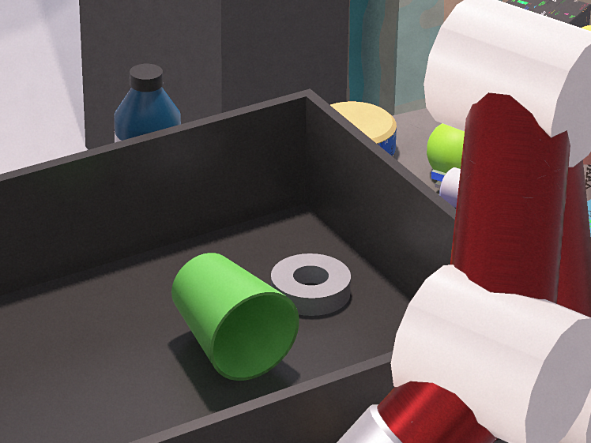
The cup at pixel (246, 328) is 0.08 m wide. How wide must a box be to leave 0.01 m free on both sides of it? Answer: That would be 0.1 m.
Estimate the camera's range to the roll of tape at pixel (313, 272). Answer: 2.09 m from the camera.
